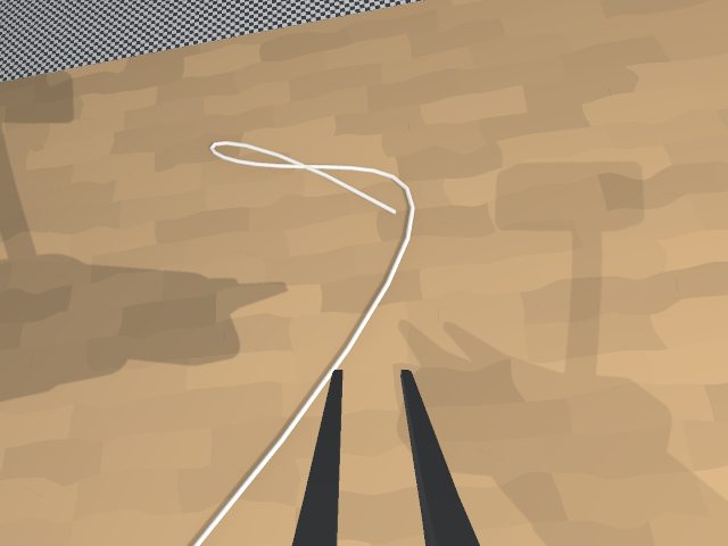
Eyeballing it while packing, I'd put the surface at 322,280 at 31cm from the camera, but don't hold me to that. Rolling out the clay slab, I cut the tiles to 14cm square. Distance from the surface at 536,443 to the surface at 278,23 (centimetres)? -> Going straight from the surface at 278,23 to the surface at 536,443 covers 150.4cm.
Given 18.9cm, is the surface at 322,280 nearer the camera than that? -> No
